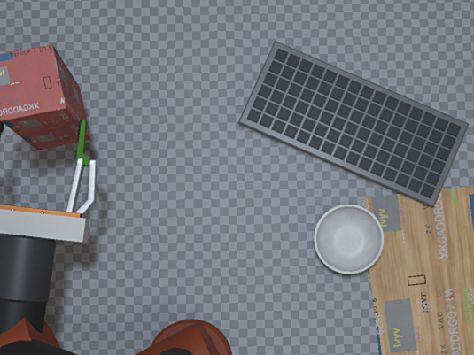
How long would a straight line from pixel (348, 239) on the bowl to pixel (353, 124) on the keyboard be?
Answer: 163 millimeters
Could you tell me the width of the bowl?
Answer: 95 millimeters
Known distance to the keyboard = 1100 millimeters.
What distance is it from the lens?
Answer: 1100 millimeters
